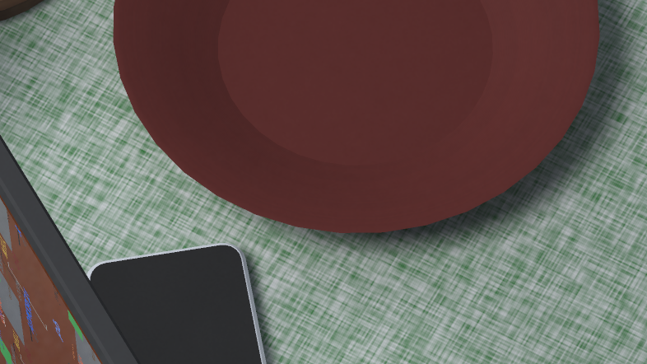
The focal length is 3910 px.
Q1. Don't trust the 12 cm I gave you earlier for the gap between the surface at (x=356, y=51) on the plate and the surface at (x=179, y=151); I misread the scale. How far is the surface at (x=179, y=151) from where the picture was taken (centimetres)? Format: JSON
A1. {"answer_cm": 165}

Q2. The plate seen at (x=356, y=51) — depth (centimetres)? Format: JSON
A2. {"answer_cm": 170}

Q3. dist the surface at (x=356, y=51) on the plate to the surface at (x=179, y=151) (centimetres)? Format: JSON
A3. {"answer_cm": 10}

